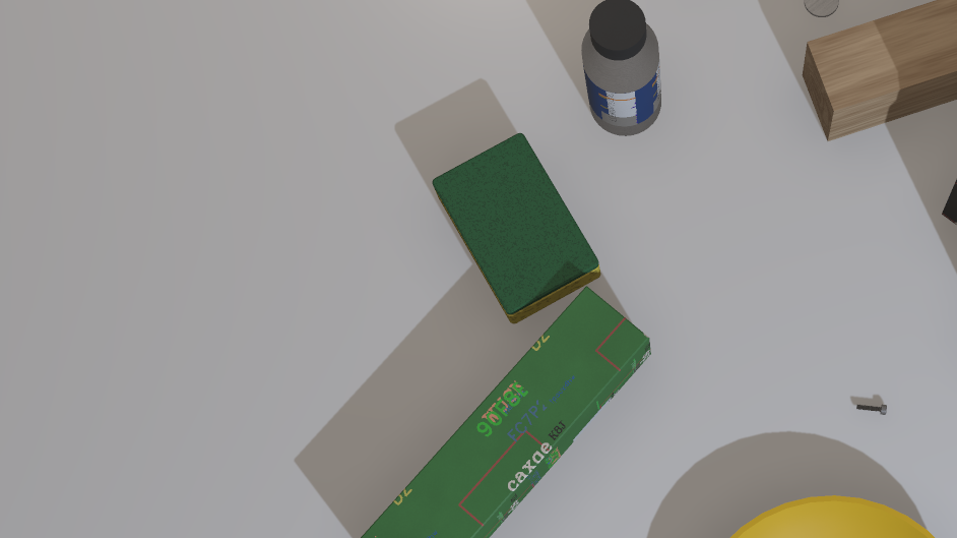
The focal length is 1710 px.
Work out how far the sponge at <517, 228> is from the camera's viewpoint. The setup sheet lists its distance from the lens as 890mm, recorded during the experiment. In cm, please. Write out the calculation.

Depth = 89.0 cm (as stated)
There's nothing to calculate: the depth is 89.0 cm.
